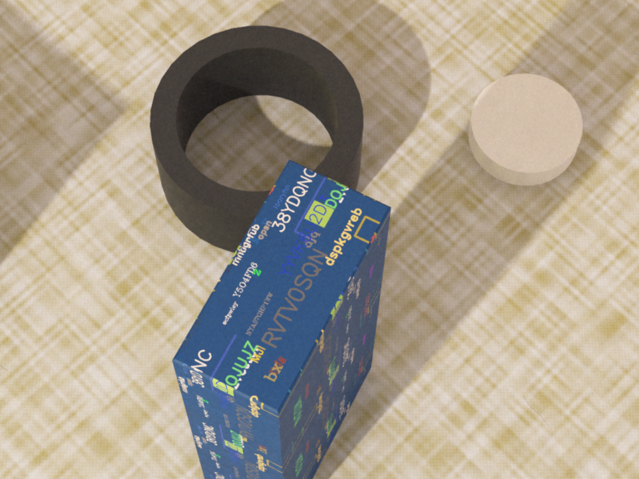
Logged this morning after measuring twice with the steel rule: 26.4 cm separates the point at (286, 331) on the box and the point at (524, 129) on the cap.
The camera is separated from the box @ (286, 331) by 50.8 cm.
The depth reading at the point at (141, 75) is 75.8 cm.
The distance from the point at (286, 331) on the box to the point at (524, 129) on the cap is 26.4 cm.
